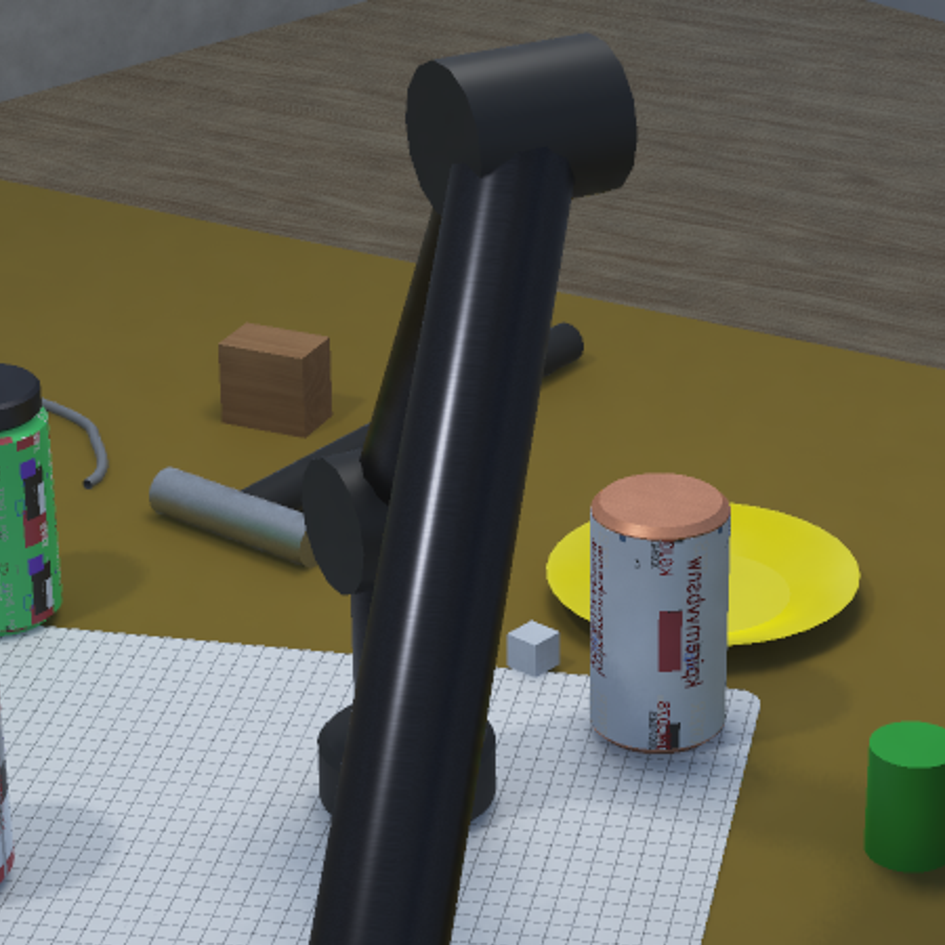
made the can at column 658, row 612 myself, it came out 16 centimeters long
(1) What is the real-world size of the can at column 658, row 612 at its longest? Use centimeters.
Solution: 16
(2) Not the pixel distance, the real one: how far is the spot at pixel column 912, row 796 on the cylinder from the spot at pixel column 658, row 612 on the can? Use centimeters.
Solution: 18
